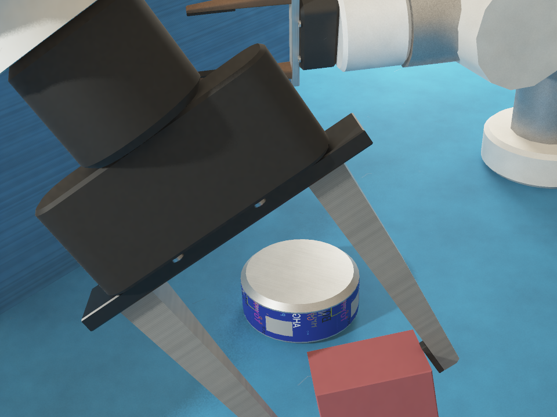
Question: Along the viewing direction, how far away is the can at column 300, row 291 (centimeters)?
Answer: 49.9 centimetres

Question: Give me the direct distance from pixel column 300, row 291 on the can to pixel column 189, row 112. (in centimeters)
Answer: 29 centimetres

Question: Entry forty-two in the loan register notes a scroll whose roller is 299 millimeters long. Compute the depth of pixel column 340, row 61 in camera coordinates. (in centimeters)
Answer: 53.6 centimetres

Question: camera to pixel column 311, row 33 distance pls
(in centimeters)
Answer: 52.5 centimetres

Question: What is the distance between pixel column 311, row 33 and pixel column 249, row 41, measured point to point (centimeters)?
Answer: 16.1 centimetres

